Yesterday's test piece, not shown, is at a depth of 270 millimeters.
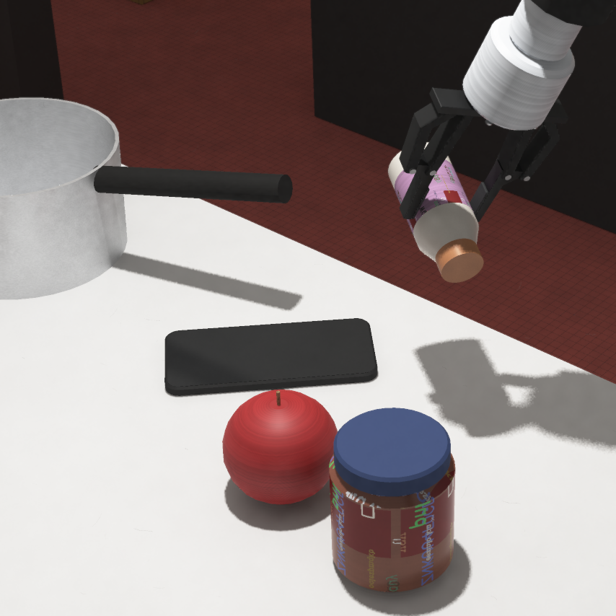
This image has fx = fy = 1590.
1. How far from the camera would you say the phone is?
About 1194 millimeters from the camera.
